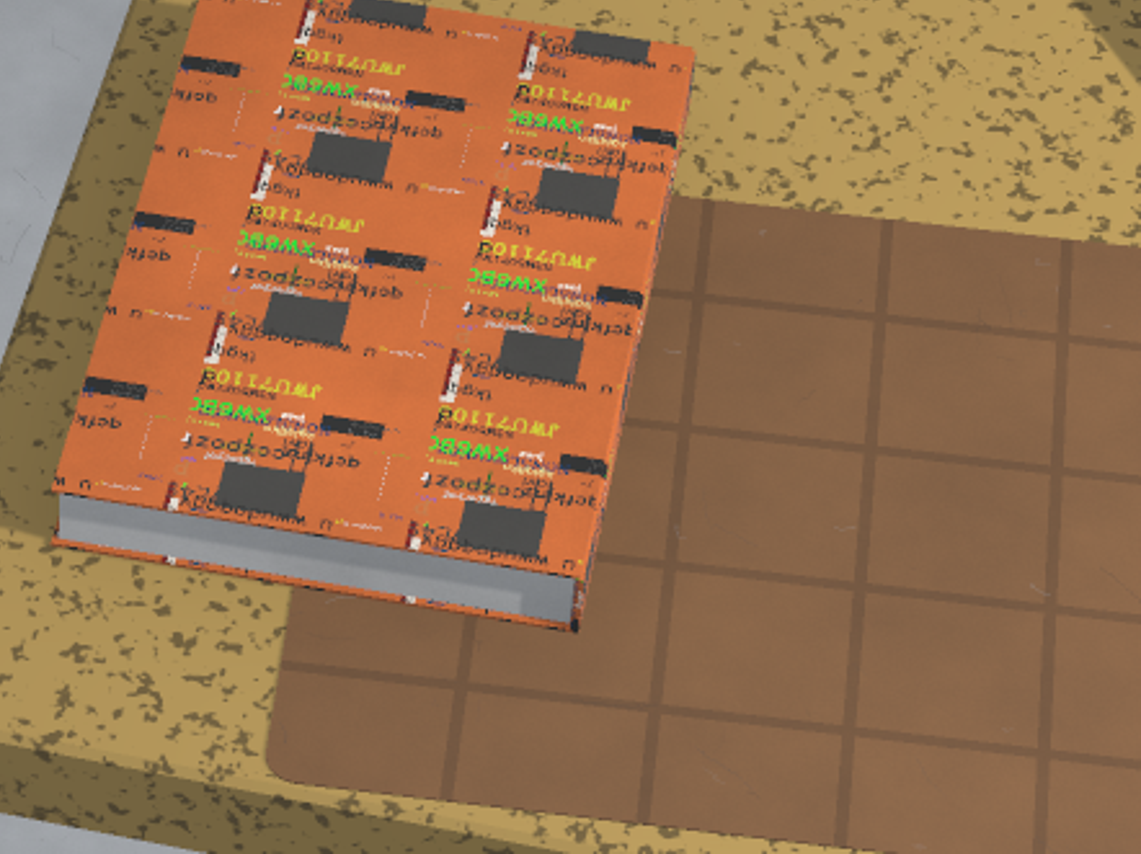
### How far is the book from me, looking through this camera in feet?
5 feet.

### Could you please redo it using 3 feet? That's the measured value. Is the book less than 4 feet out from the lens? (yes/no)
Yes.

